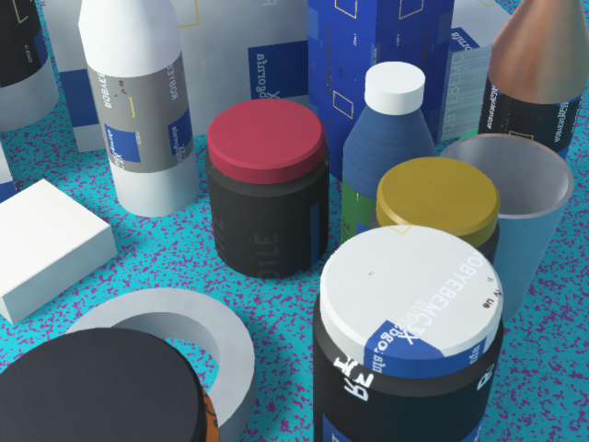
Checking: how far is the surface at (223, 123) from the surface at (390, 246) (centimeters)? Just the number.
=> 19.2
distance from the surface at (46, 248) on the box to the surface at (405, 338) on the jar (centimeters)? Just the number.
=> 29.1
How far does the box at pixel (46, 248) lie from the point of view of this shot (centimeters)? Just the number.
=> 49.6
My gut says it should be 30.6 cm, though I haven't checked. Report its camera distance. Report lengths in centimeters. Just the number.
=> 49.6
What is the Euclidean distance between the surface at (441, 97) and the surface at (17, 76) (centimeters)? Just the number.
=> 32.6
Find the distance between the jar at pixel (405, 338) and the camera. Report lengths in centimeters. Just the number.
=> 28.2
